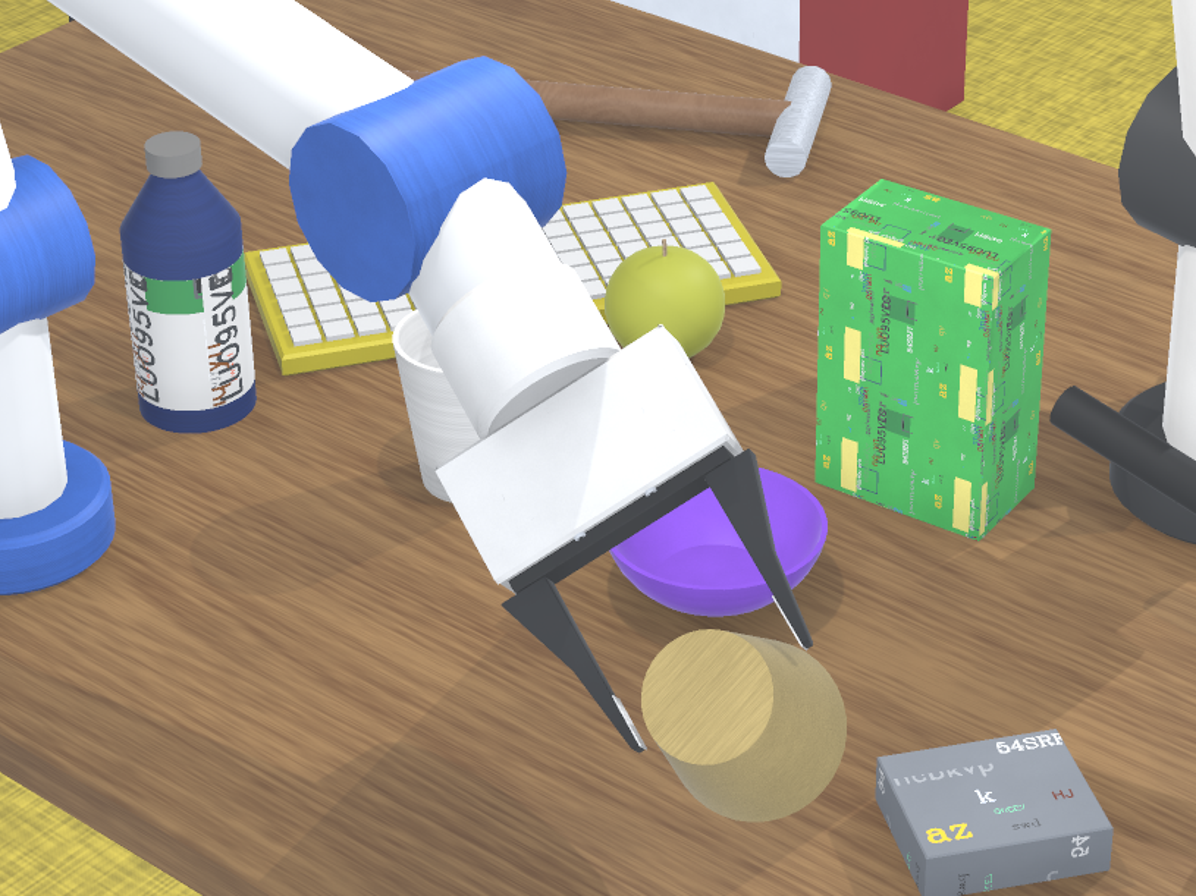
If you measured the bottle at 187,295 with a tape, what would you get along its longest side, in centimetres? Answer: about 17.2 centimetres
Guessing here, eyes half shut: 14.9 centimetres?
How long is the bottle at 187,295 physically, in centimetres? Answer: about 17.2 centimetres
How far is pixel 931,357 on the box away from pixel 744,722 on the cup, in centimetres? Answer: about 43.5 centimetres
